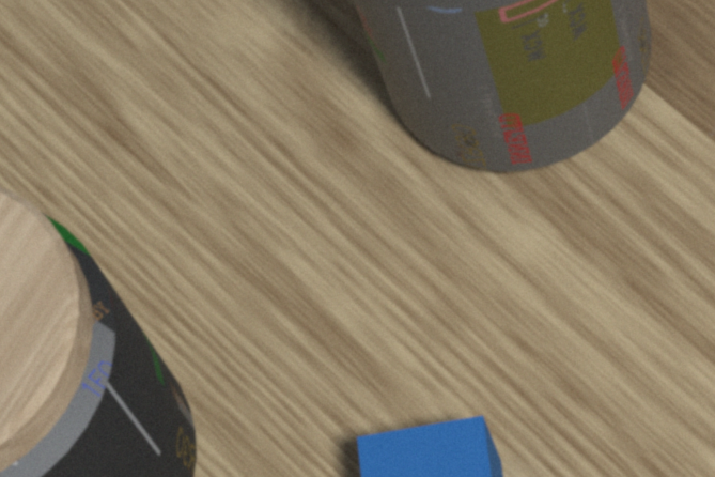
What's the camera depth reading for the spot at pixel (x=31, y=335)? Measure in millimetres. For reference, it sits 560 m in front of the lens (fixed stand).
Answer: That 560 m doesn't fit this picture. I'd estimate 562 millimetres.
